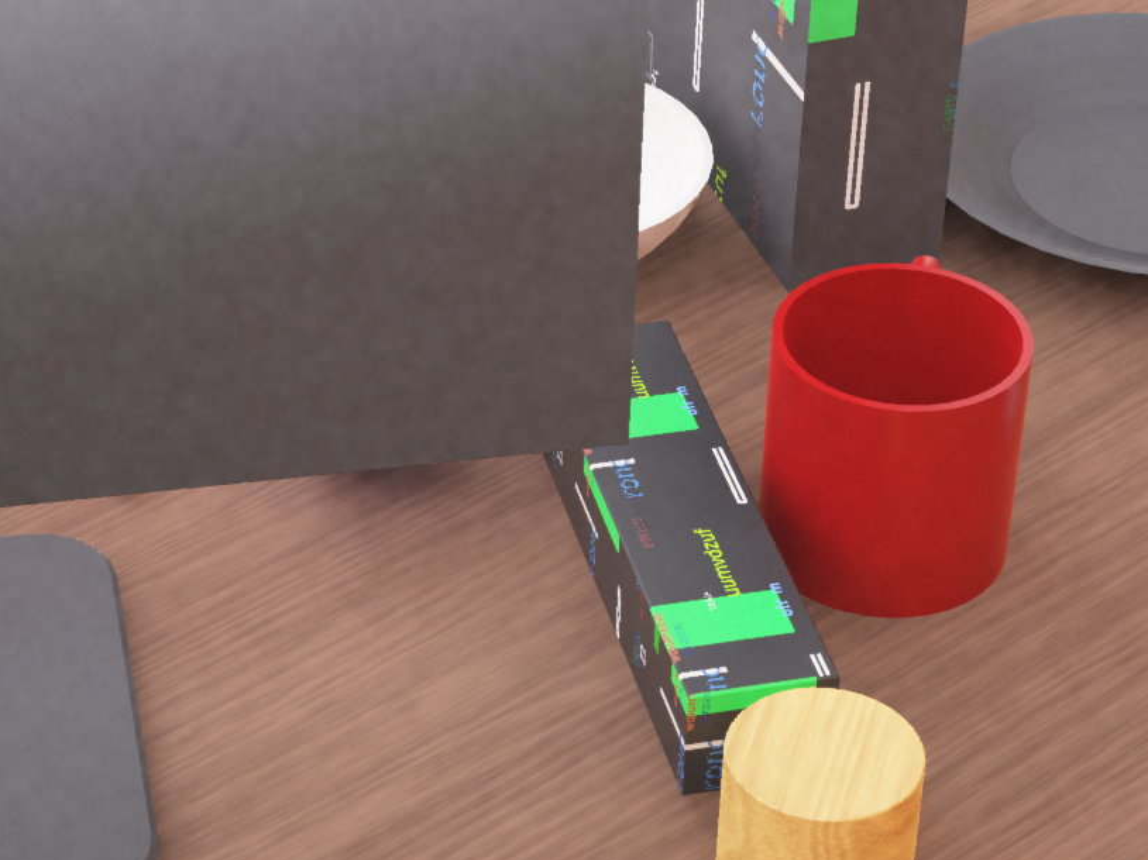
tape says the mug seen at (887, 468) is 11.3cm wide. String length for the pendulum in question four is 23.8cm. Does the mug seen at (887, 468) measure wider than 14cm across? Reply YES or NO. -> NO
